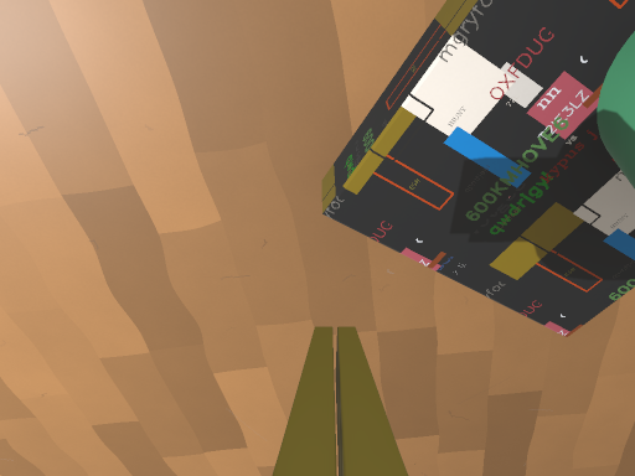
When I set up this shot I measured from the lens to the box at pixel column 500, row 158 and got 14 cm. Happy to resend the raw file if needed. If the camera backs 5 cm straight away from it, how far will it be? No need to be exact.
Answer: 19 cm
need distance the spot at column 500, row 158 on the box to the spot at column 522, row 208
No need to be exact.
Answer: ~2 cm
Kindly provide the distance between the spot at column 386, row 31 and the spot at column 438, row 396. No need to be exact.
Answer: ~18 cm
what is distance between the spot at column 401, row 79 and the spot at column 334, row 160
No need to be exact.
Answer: ~4 cm
